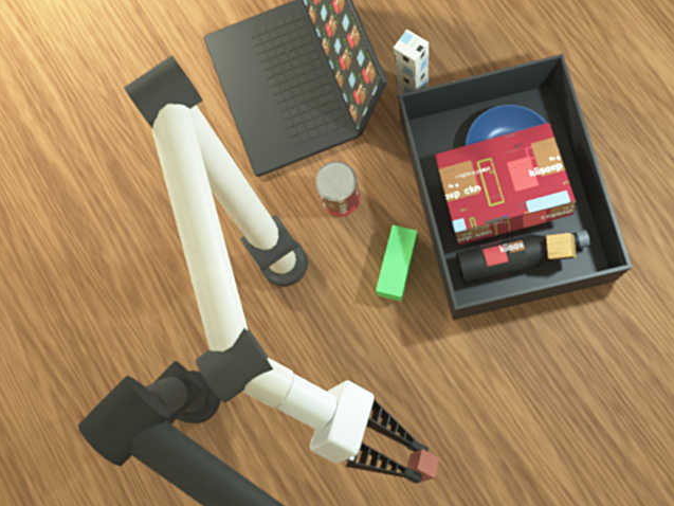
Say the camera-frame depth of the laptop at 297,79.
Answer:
The camera is 163 cm from the laptop at 297,79.
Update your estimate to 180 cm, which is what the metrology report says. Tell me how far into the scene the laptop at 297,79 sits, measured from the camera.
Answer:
From what you told me, 180 cm.
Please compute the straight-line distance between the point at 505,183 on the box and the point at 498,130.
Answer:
It comes to 20 cm.
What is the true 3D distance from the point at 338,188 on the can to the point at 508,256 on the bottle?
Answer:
It comes to 36 cm.
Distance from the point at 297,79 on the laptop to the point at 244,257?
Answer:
It comes to 41 cm.
